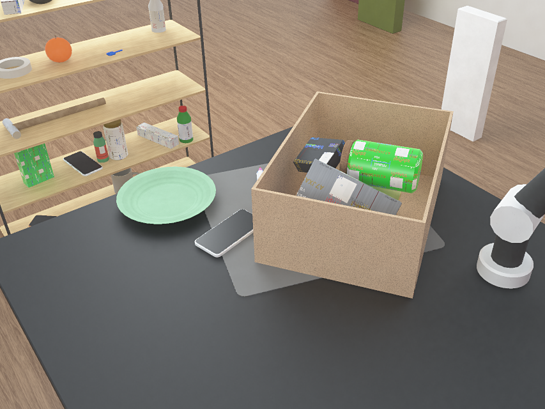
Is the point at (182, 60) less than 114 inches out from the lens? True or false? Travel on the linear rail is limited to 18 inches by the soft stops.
false

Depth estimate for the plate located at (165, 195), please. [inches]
52 inches

